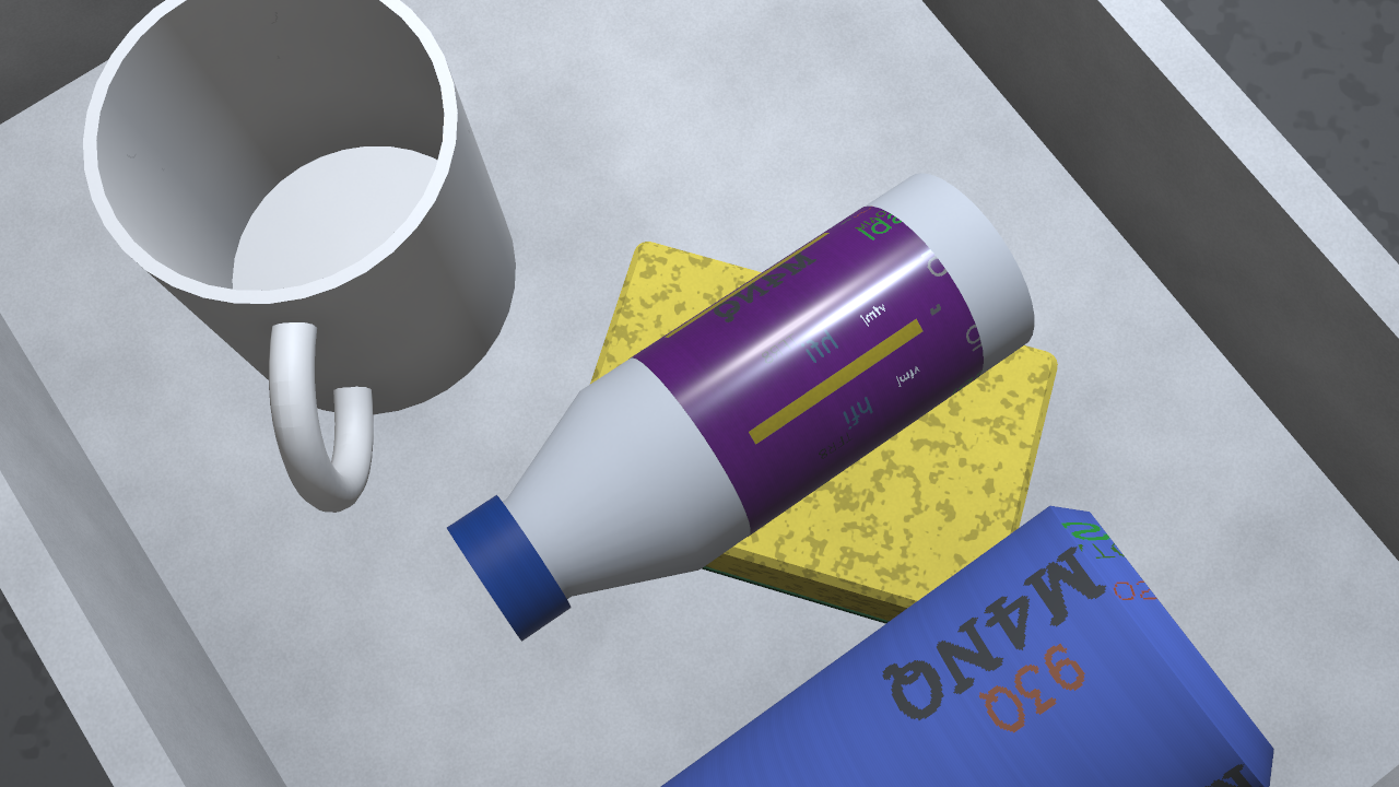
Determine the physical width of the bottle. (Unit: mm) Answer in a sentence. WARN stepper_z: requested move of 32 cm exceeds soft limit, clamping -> I'd estimate 46 mm.
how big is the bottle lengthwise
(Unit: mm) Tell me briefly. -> Roughly 135 mm at its longest.
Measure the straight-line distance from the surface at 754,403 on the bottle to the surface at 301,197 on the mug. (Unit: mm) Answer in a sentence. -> I get 177 mm.
